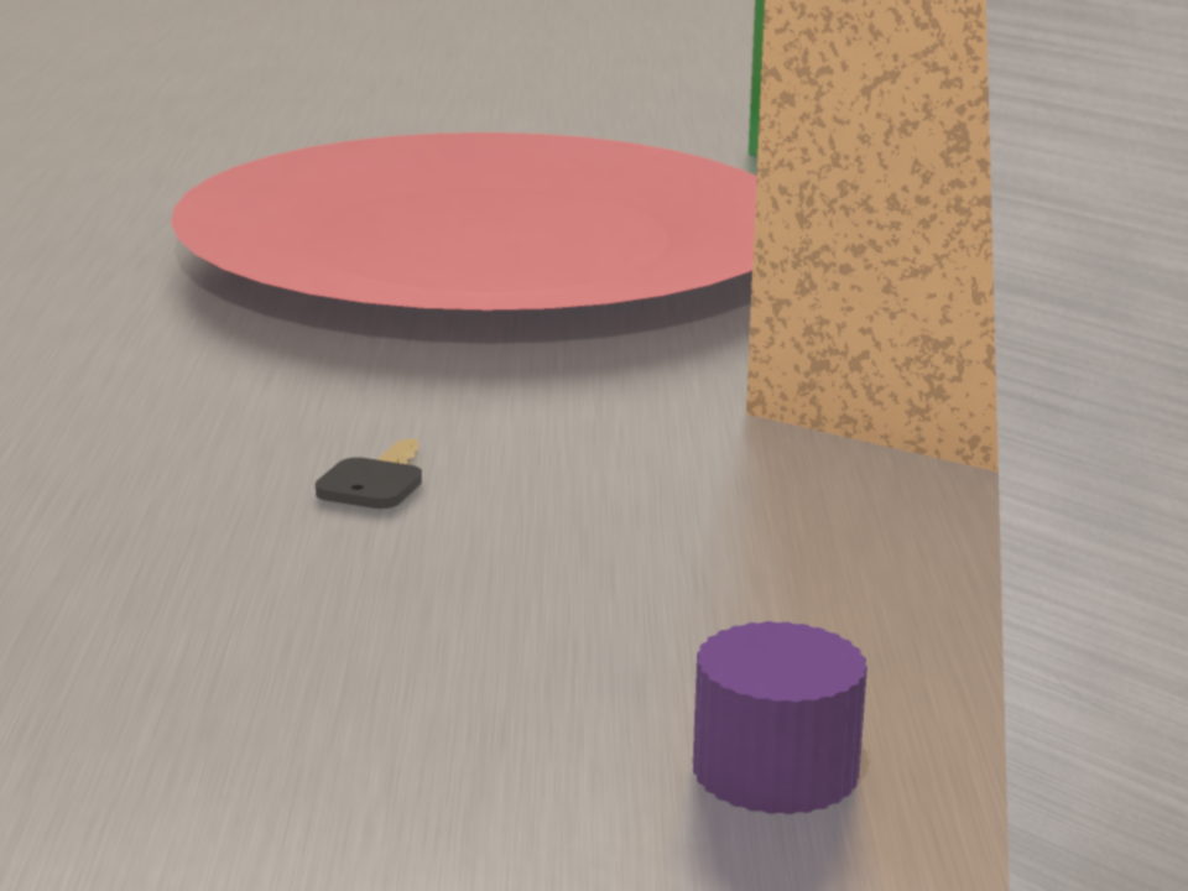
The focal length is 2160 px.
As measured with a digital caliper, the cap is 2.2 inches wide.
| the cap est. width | 2.2 inches. |
